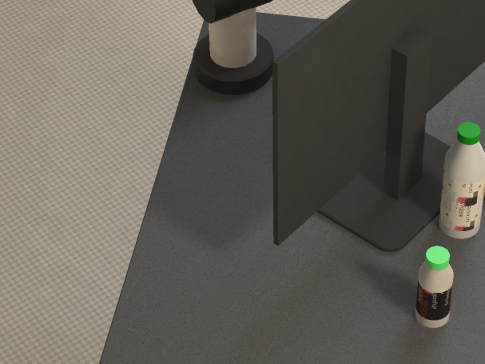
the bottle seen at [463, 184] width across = 0.05 m
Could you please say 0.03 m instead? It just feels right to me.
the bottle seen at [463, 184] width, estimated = 0.05 m
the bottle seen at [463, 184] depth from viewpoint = 2.21 m
